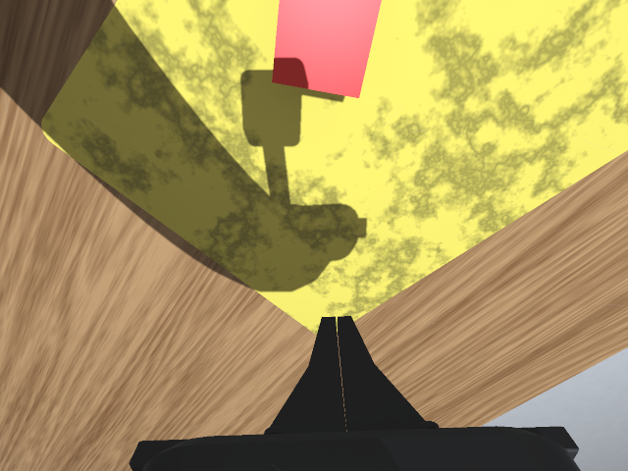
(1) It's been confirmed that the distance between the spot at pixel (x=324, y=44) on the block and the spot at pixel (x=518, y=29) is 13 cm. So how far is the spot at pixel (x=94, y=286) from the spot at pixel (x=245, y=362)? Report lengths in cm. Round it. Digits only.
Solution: 17
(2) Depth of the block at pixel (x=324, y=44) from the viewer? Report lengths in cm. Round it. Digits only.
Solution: 15
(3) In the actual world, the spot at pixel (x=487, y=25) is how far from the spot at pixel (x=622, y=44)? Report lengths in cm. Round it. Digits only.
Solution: 9
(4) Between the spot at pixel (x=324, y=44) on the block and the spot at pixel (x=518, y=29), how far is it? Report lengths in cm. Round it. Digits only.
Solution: 13
